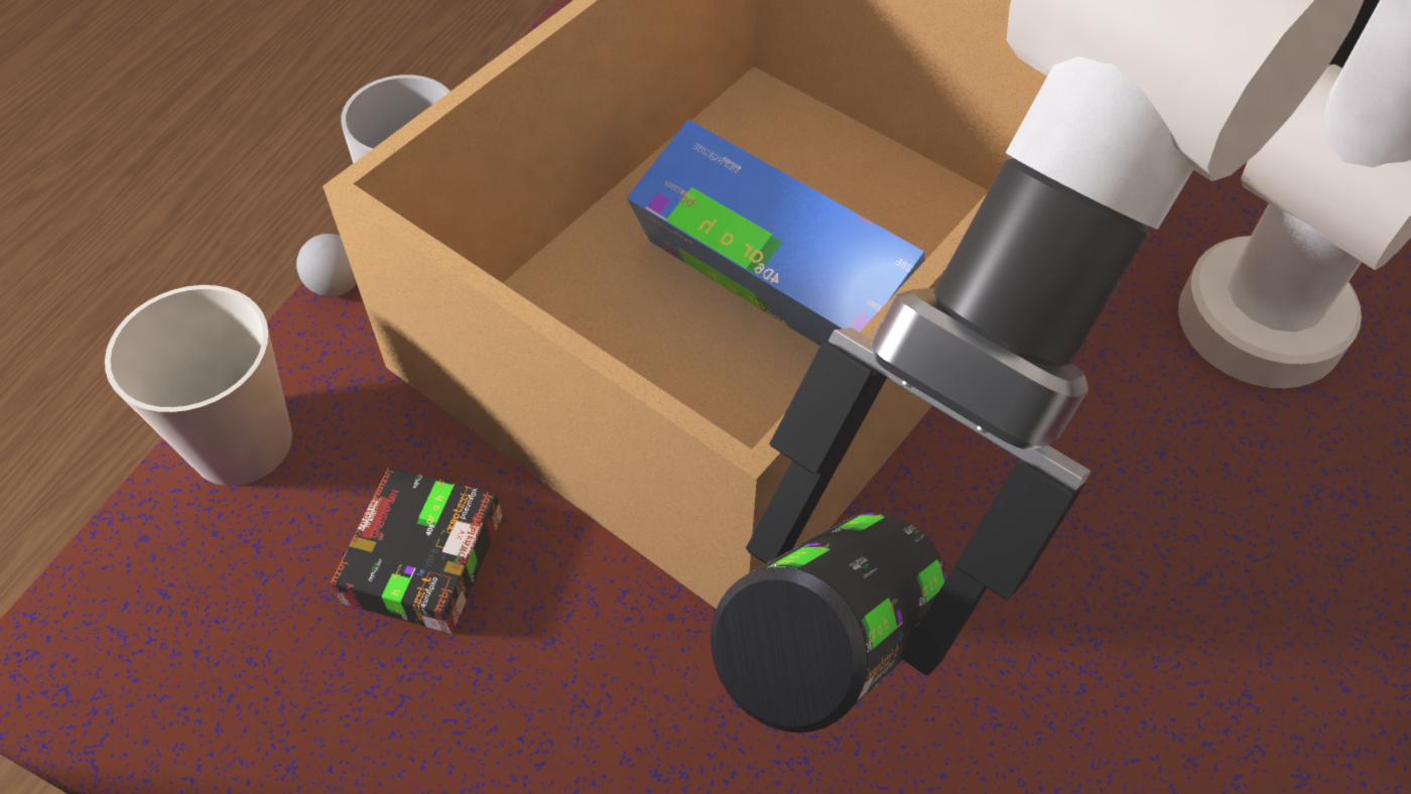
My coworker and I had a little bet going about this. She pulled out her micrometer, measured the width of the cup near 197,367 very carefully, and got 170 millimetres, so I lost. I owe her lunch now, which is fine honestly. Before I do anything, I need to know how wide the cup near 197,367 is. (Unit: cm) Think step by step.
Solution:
True span = 17.0 cm, as given
No estimate is needed, so the answer is 17.0 cm.
